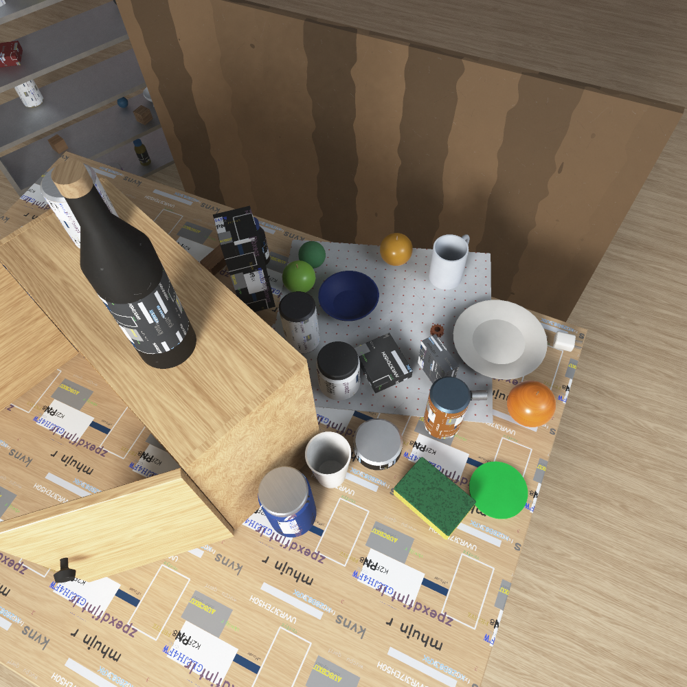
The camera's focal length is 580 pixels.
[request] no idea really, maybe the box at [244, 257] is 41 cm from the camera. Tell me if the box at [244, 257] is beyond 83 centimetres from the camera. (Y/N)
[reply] Y
